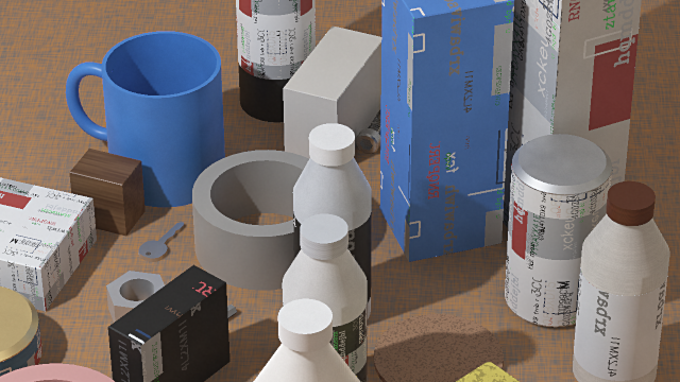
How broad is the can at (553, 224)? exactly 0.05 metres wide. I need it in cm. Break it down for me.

Real size ~ 5.0 cm, as given
Answer: 5.0 cm
